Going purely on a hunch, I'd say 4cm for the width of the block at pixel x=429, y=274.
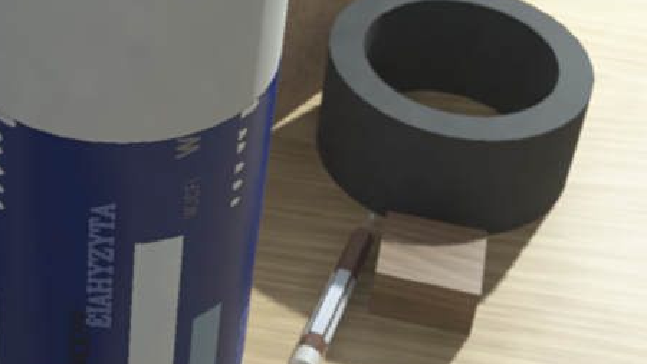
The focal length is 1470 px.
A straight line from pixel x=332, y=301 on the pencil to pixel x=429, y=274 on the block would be 3.5cm long.
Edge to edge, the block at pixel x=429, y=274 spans 3.6cm.
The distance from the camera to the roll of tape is 61.8cm.
